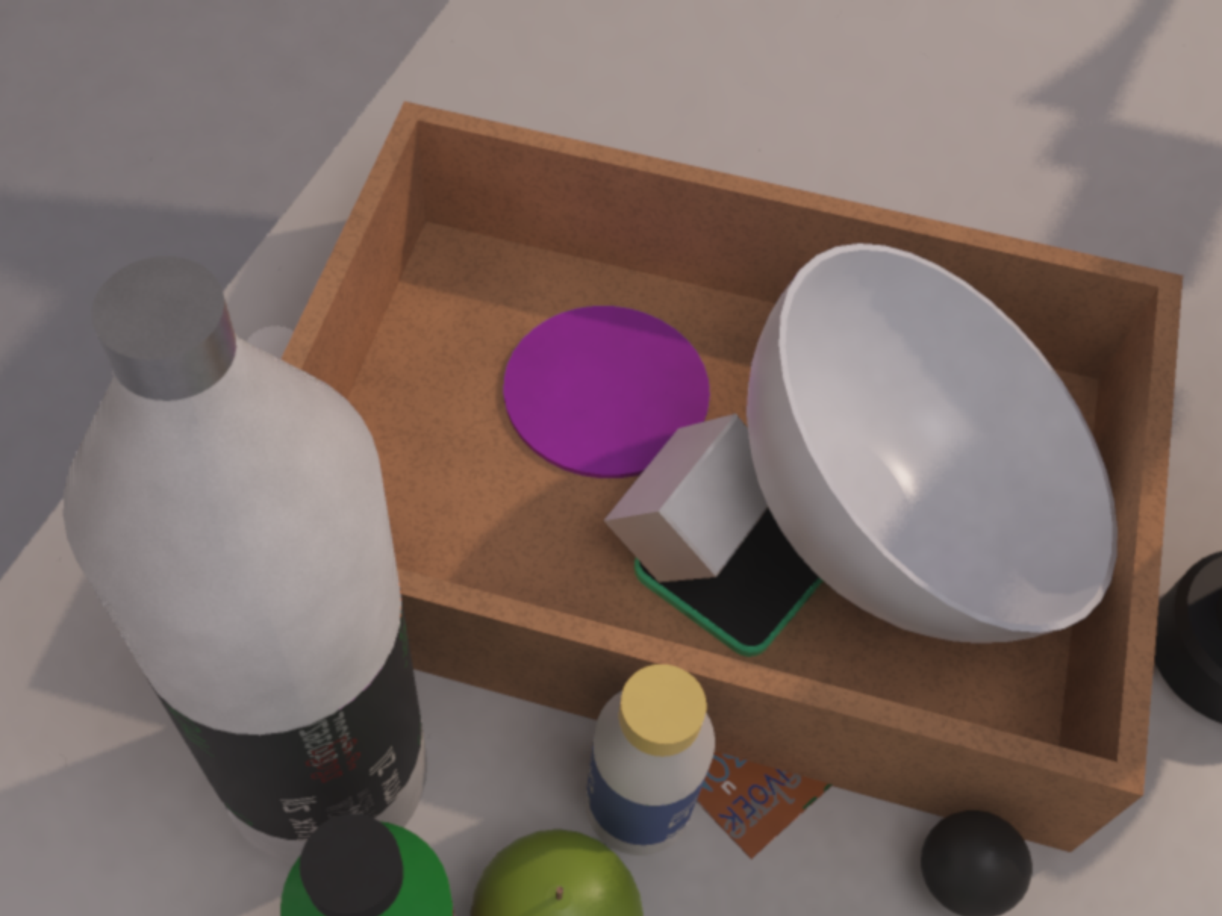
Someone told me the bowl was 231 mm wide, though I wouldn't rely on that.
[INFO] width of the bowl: 177 mm
